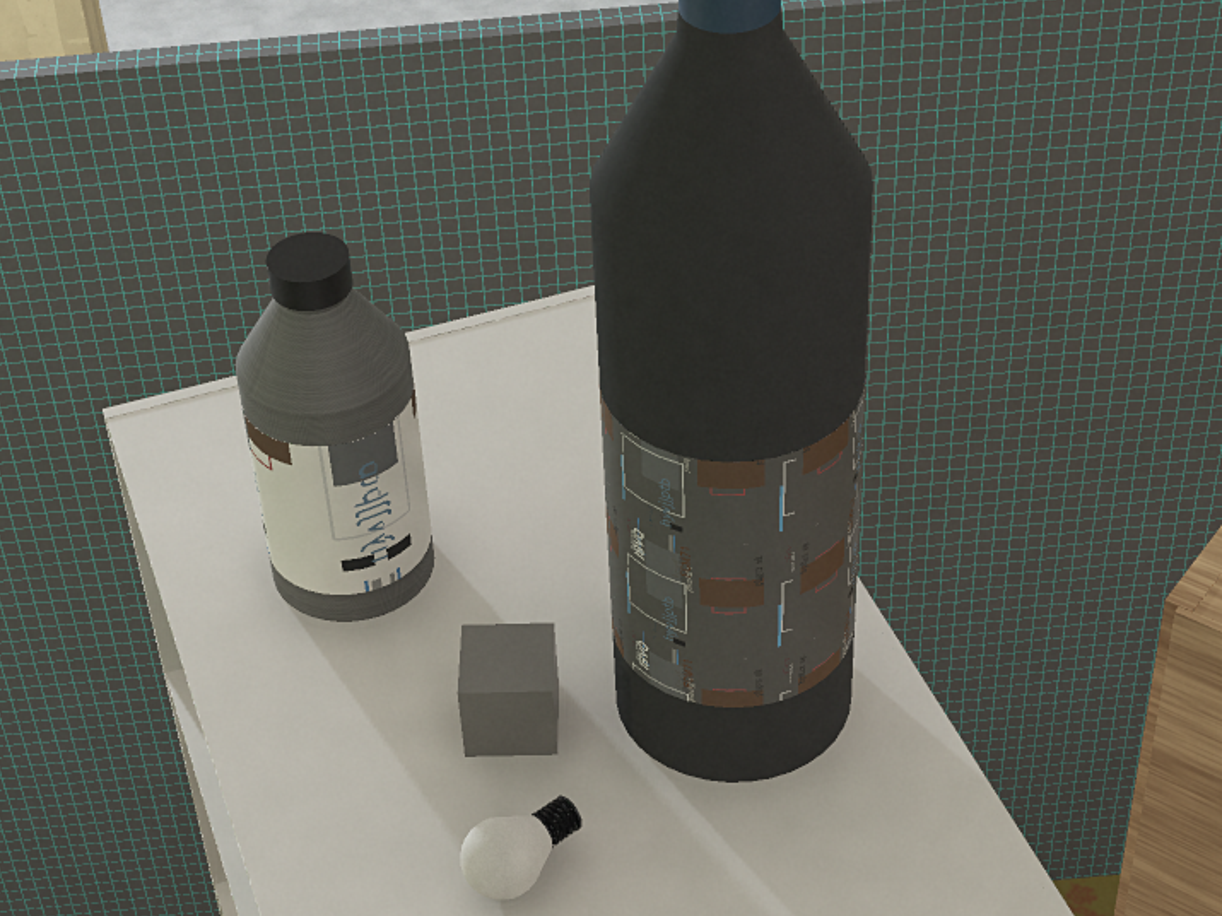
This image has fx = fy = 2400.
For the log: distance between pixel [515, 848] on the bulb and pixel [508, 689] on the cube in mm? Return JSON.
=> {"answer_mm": 67}
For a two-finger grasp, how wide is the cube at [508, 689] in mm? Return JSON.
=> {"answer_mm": 36}
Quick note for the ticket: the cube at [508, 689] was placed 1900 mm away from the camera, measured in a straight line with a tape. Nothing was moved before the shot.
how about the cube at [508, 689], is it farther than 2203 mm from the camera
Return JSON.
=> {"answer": false}
